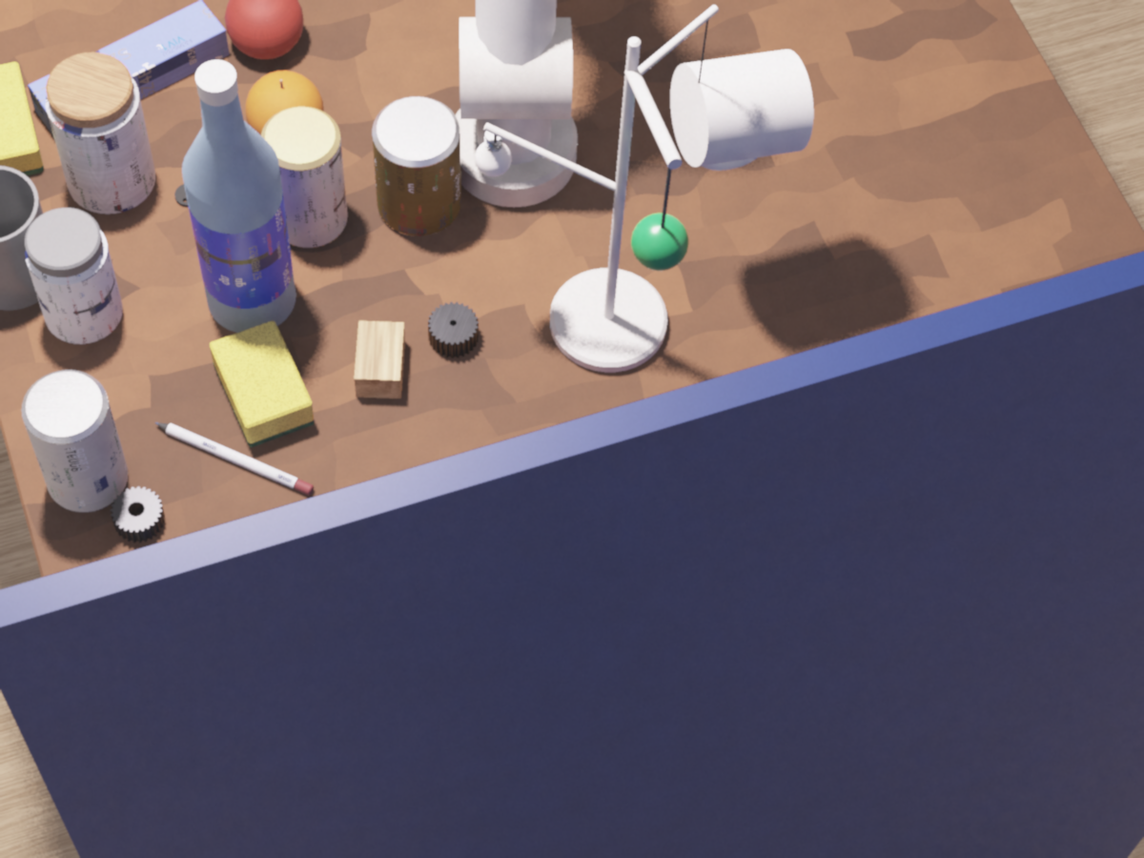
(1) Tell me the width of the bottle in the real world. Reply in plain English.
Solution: Looks like 0.07 m.
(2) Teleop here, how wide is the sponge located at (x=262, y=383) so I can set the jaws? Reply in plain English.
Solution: 0.06 m wide.
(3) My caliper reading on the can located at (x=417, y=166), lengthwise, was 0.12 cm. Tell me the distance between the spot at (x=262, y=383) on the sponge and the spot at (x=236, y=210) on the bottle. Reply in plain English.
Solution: They're about 0.16 m apart.
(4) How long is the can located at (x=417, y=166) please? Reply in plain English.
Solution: That 0.12 cm doesn't fit this picture. I'd estimate 0.12 m.
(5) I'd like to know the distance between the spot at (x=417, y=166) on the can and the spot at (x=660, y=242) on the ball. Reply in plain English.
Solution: Close to 0.31 m.
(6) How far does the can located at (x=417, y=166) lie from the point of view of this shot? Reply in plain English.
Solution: I'd estimate 1.87 m.
